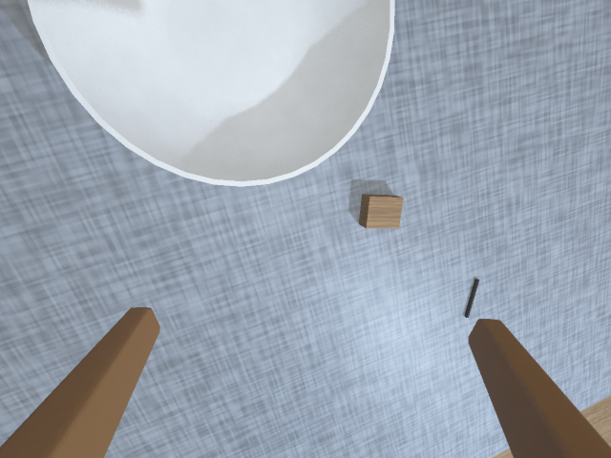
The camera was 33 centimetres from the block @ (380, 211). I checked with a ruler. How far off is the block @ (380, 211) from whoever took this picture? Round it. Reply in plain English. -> 33 centimetres from the camera.
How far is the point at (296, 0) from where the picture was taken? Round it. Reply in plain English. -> The camera is 27 centimetres from the point at (296, 0).
